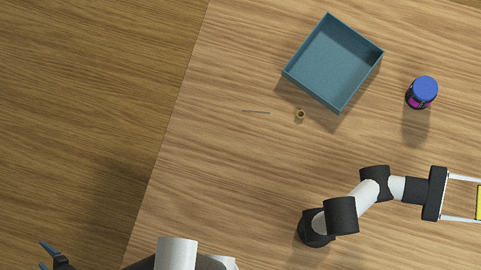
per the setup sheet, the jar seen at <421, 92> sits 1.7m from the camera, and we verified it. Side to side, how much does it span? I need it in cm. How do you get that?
Distance from the camera ≈ 170.0 cm, as given
Edge pixels: (410, 106), (433, 78)
Apparent size = √((433 - 410)² + (106 - 78)²) = 36 px
Focal length ≈ 690 px
True size = distance from the camera × apparent size / focal length = 170.0 × 36 / 690 = 8.9 cm
